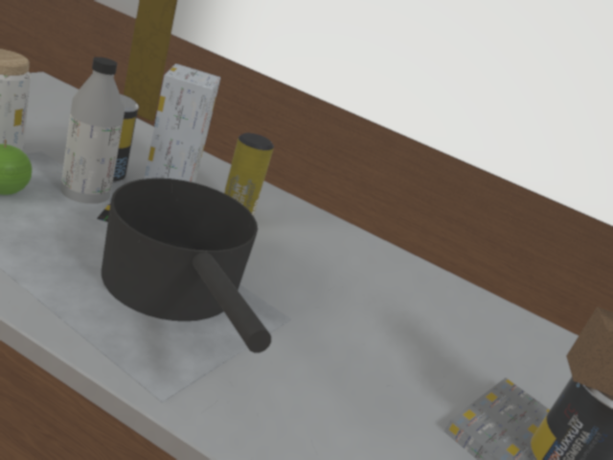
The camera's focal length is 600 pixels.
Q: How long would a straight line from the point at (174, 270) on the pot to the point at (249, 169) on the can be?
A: 26.9 cm
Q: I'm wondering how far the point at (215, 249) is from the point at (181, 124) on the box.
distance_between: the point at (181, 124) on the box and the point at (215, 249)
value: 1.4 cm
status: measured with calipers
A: It looks closer to 18.9 cm, so I'd double-check that 1.4 cm.
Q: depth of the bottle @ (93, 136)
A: 79 cm
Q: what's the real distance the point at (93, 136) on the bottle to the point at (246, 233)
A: 24.5 cm
